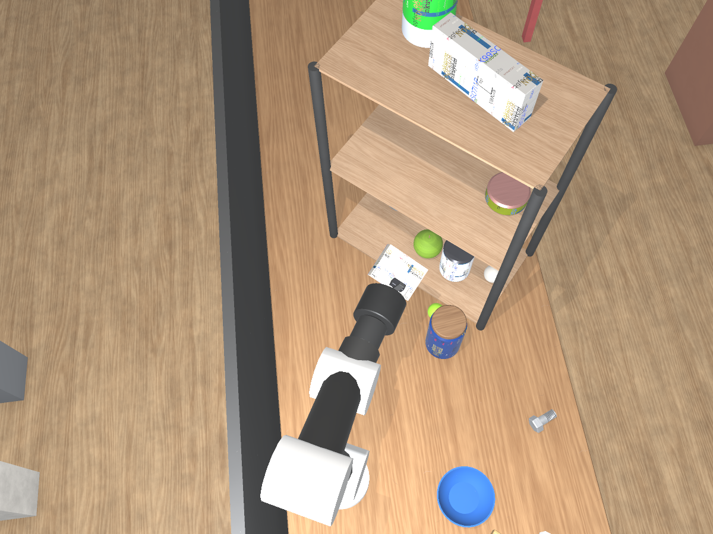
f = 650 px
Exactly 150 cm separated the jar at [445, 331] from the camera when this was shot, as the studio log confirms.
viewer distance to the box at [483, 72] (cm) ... 107.7
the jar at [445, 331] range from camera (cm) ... 150
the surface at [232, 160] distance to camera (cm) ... 141.7
